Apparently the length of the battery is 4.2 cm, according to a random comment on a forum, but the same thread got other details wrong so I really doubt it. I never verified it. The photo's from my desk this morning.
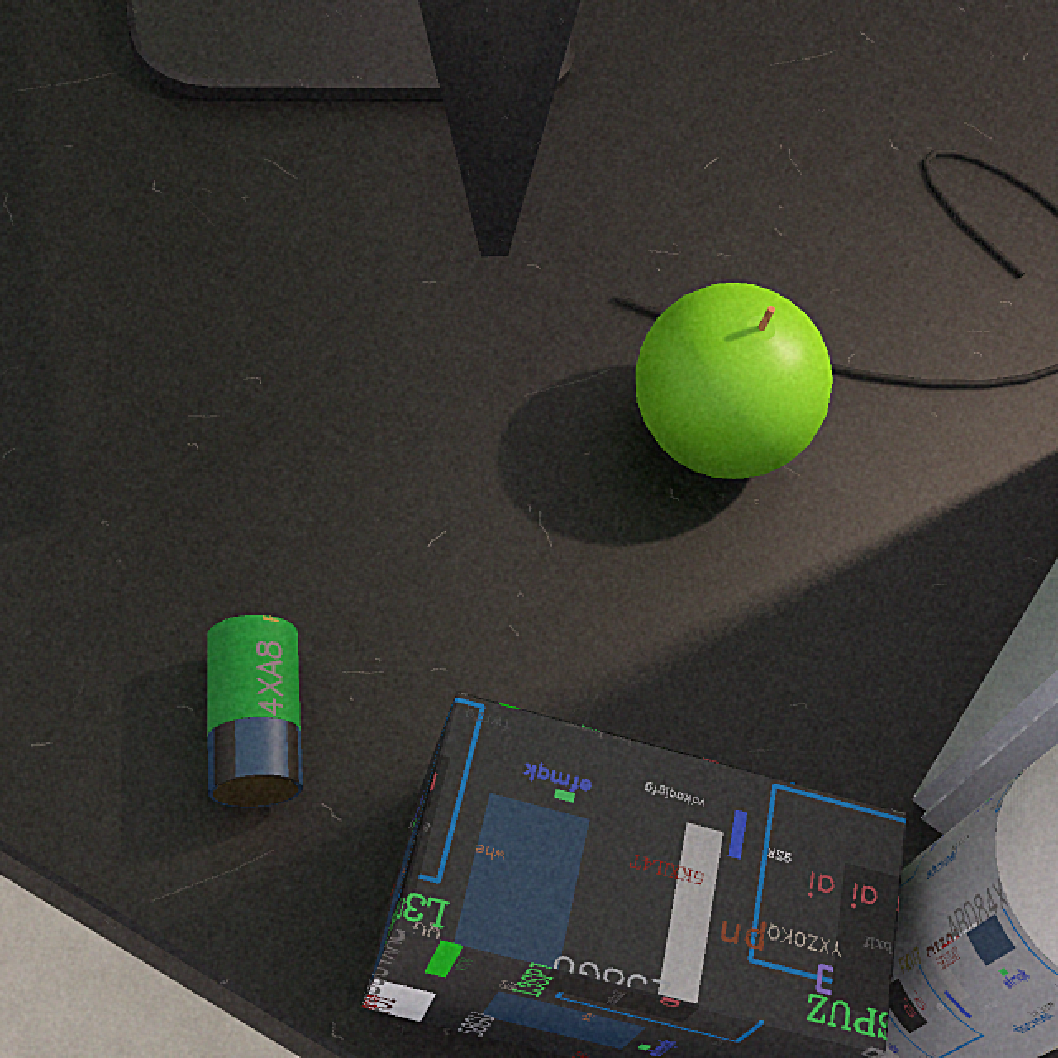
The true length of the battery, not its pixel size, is 5.4 cm.
